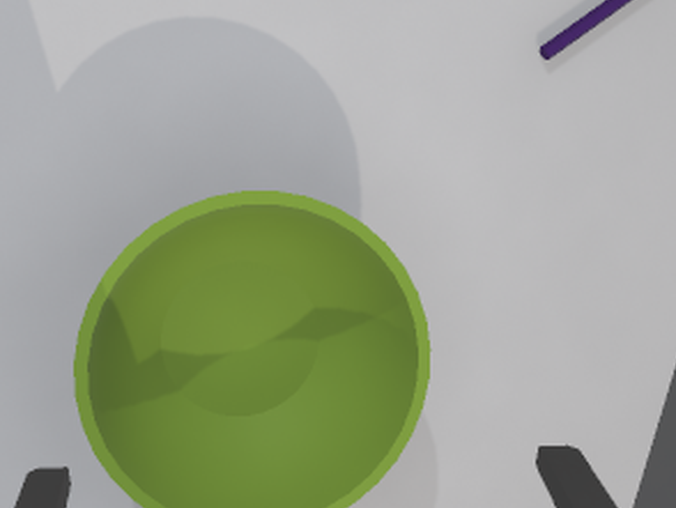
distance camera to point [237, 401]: 206 mm
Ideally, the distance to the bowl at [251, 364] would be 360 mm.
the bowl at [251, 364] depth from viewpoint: 205 mm
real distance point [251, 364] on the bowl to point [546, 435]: 94 mm
